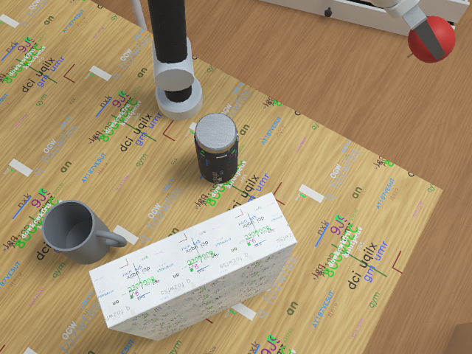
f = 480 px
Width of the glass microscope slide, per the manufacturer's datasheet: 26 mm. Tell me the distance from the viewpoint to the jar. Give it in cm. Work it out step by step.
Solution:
Physical size ≈ 6.0 cm
Endpoints: (195, 148), (237, 148)
Size in pixels = 237 − 195 = 42 px
Distance from the camera = focal length × physical size ÷ size in pixels = 480 × 6.0 ÷ 42 = 68.6 cm
